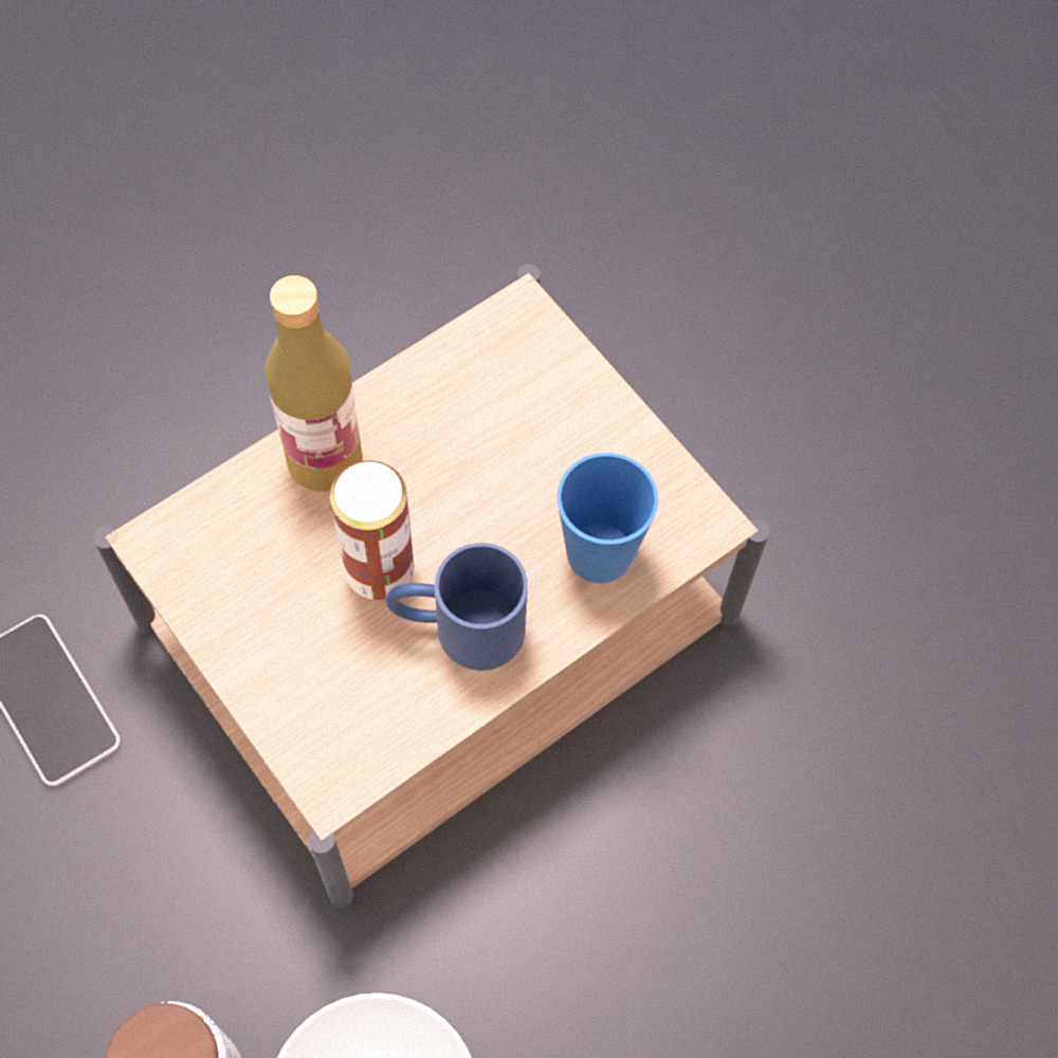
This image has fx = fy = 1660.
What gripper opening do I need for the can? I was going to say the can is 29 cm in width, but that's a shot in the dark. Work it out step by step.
Depth ~ 116.3 cm
Edge pixels: (337, 537), (410, 523)
Apparent span = sqrt((410 - 337)**2 + (537 - 523)**2) = 74 px
Actual span = depth * apparent span / focal length = 116.3 * 74 / 1660 = 5.2 cm
